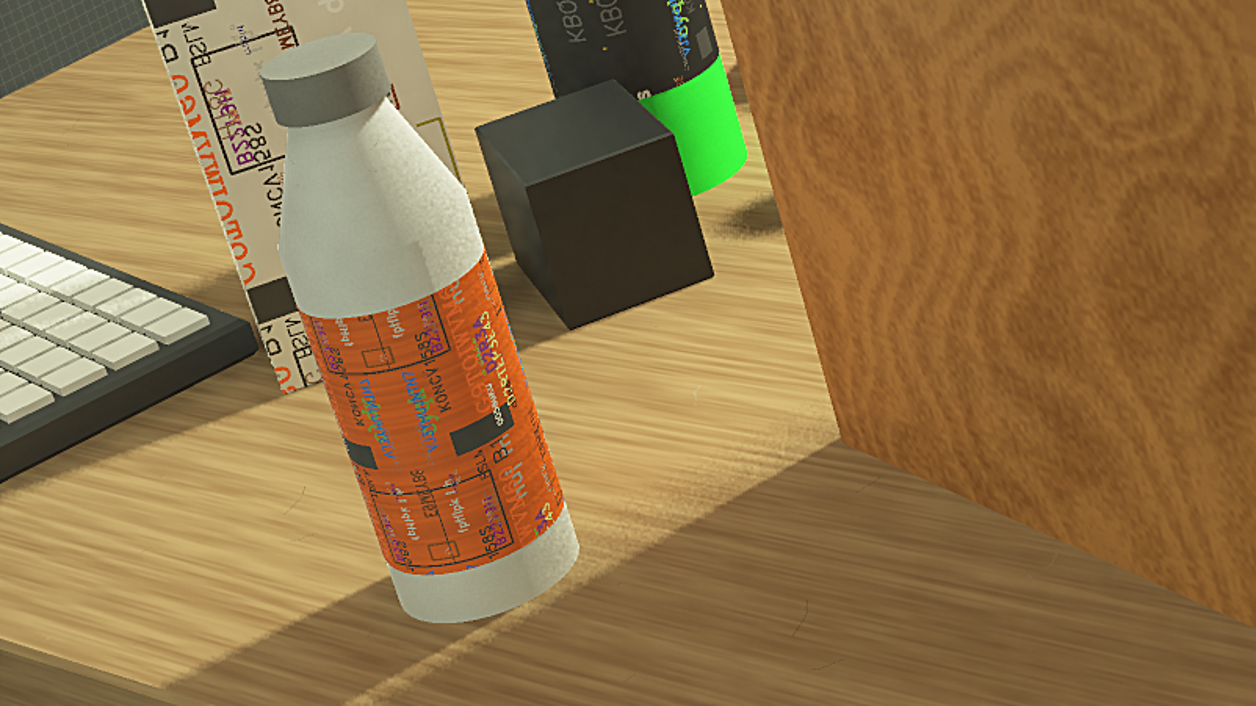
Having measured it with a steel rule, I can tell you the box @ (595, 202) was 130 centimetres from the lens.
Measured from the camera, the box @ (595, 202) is 130 centimetres away.
